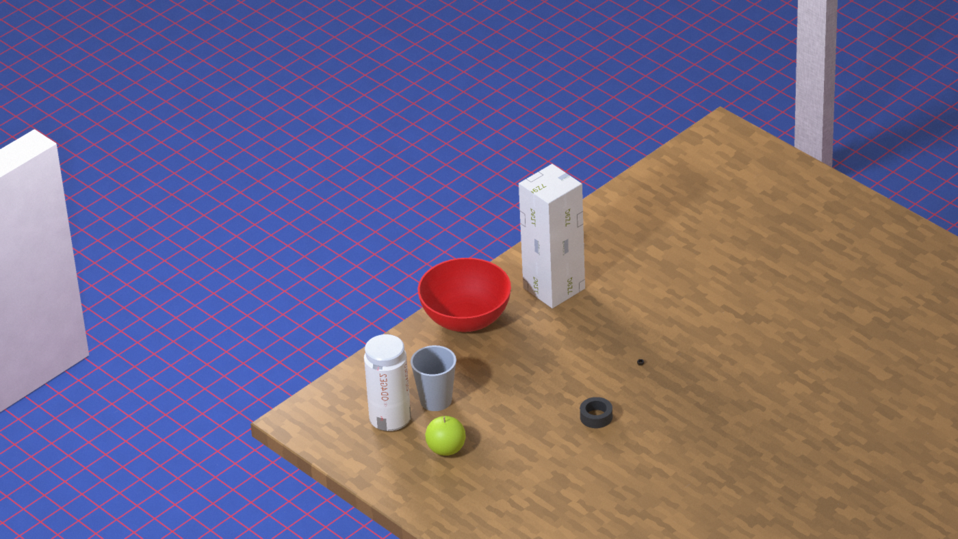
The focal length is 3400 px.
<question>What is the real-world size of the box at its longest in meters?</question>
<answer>0.23 m.</answer>
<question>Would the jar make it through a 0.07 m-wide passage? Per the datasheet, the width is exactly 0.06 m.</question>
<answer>Yes.</answer>
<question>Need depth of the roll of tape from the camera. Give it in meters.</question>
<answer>4.96 m.</answer>
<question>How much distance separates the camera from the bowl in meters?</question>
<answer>5.16 m.</answer>
